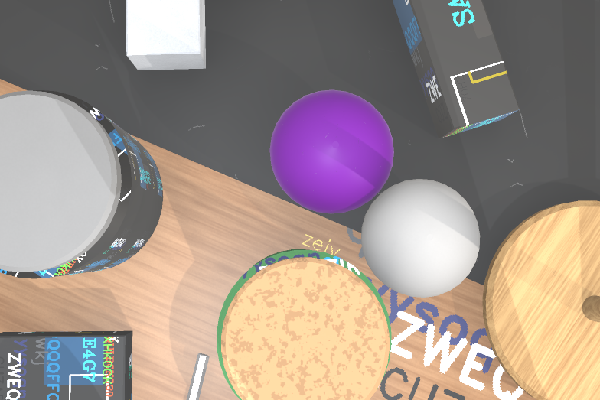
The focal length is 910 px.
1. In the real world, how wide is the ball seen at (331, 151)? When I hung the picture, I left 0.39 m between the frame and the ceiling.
0.064 m.
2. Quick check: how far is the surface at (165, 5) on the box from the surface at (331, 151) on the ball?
0.122 m.
